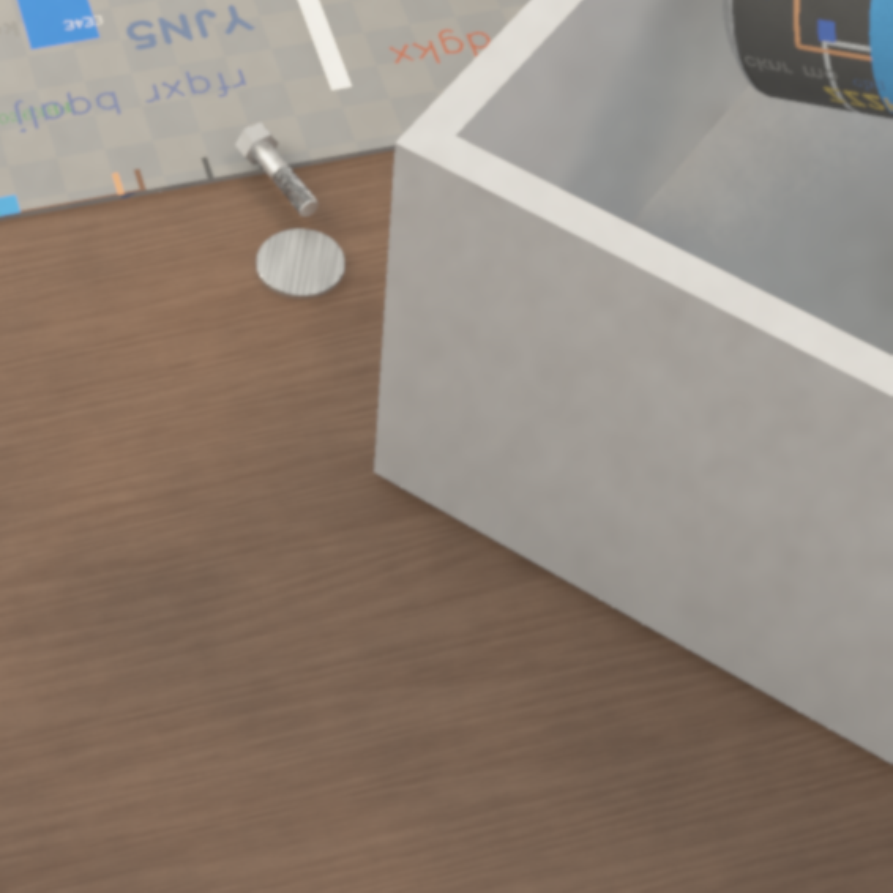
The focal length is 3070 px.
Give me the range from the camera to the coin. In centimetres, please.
roughly 82 cm
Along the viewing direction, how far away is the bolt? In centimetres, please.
roughly 83.3 cm
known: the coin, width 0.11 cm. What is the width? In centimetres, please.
0.11 cm can't be right. It looks like about 2.3 cm.
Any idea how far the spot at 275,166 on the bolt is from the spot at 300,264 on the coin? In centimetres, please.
roughly 3.1 cm
